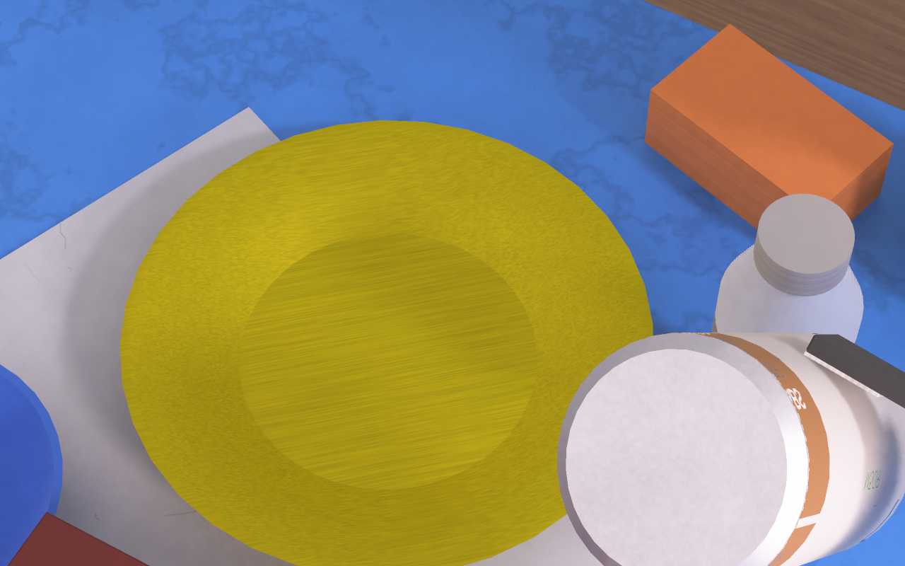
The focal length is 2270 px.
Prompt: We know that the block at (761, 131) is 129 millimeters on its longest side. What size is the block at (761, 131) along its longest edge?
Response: 129 millimeters.

